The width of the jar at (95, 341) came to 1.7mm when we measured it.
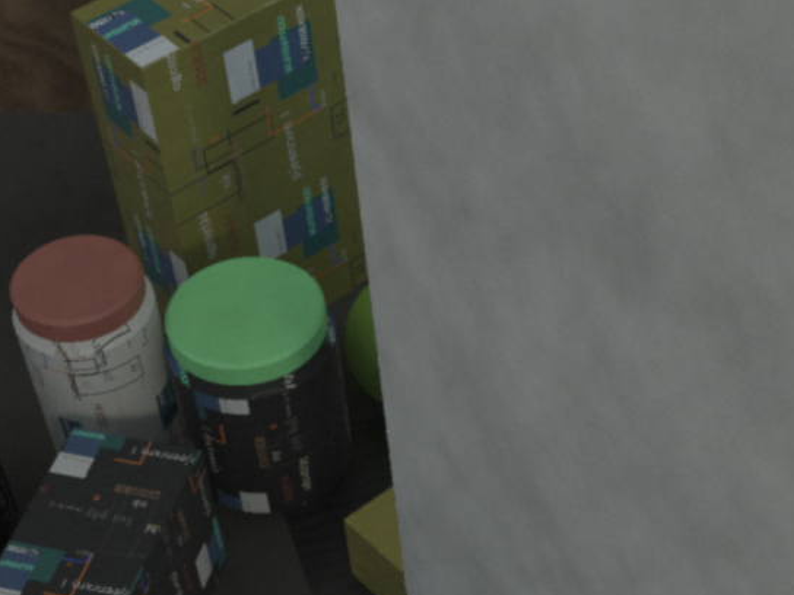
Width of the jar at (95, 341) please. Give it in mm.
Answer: Roughly 67mm. The 1.7mm figure must have the wrong number or unit.
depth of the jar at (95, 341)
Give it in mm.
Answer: 850mm
